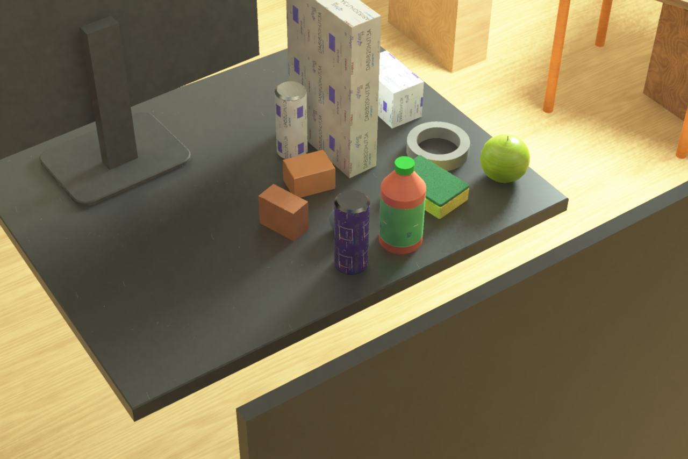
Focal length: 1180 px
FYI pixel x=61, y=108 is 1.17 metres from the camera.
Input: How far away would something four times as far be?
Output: 4.68 metres.
